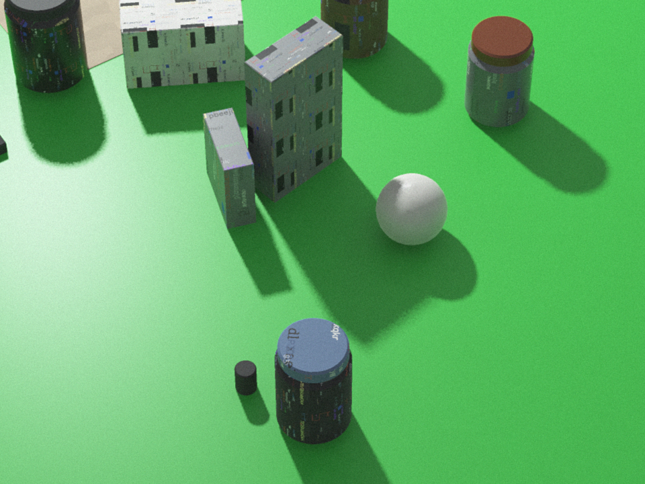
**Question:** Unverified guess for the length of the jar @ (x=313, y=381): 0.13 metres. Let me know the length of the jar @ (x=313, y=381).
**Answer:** It's 0.11 metres long.

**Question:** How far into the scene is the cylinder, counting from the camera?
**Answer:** About 1.83 metres.

